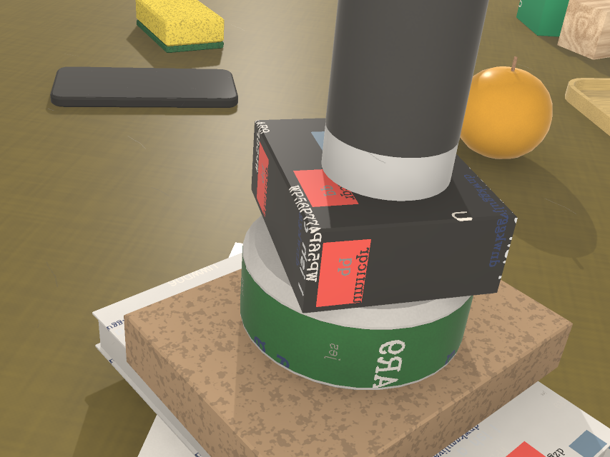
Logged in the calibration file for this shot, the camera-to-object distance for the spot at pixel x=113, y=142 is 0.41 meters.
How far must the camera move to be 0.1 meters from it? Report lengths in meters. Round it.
That comes to 0.31 meters.
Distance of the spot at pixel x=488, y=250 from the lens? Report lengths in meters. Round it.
0.18 meters.
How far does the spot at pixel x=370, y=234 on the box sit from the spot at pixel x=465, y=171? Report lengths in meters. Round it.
I get 0.04 meters.
